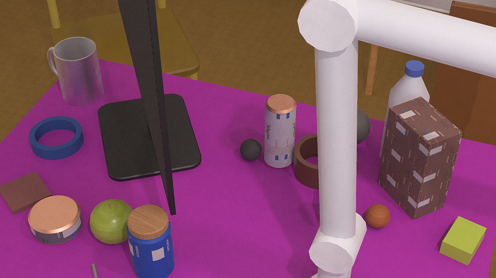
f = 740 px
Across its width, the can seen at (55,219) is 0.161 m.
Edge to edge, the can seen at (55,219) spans 0.161 m.
